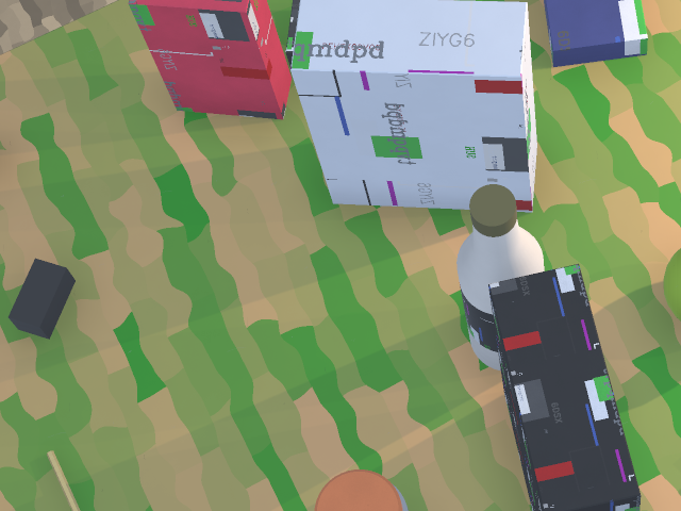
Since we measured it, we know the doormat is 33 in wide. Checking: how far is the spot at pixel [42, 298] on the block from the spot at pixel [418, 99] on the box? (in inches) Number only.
13.9
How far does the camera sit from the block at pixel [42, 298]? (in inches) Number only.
54.2
